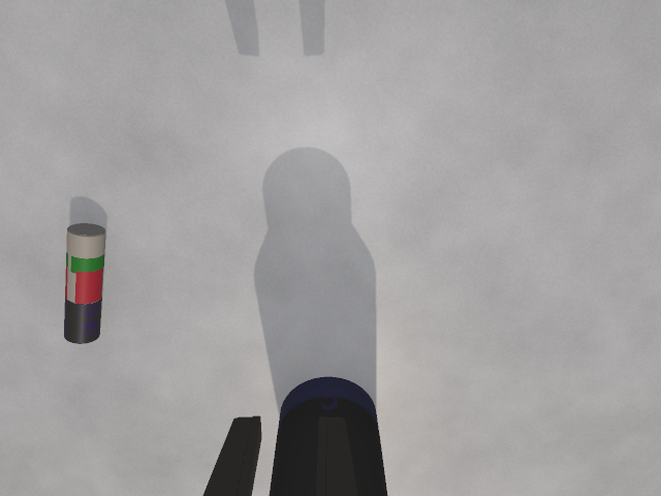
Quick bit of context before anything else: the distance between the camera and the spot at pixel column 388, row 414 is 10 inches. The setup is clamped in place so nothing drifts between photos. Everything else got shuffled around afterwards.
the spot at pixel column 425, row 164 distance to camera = 8.3 inches
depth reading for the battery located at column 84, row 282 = 8.4 inches
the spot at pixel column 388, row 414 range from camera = 10 inches
